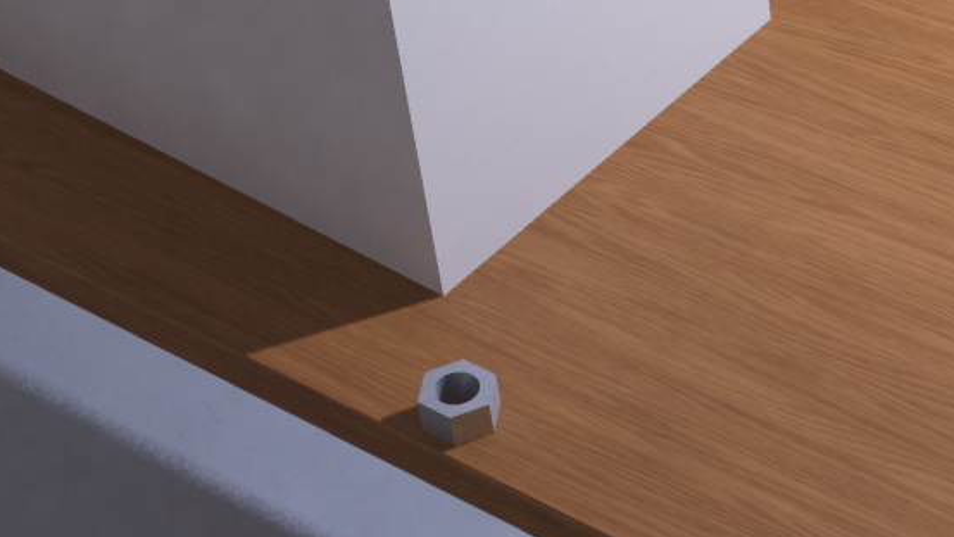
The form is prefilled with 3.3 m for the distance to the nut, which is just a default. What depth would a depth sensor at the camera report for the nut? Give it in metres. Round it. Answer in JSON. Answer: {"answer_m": 1.6}
